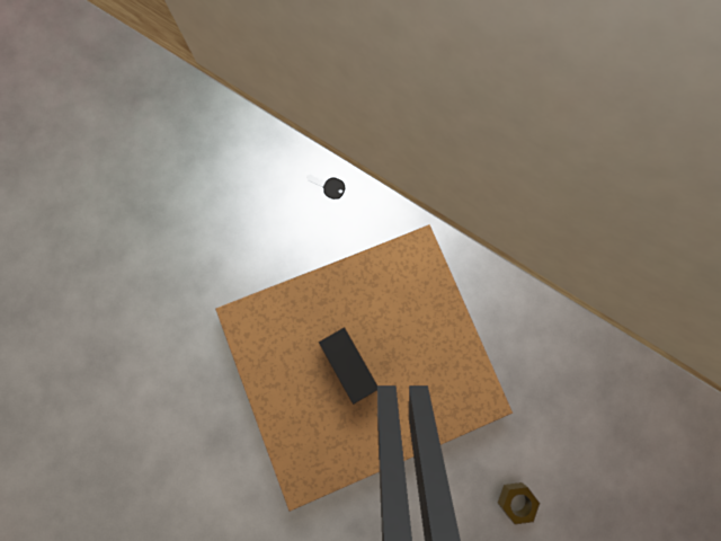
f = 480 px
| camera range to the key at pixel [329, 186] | 52.3cm. |
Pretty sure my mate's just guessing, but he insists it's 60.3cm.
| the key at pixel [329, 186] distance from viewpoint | 52.3cm. |
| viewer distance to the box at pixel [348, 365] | 41.6cm. |
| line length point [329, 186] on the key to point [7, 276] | 34.6cm. |
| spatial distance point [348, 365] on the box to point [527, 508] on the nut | 23.7cm. |
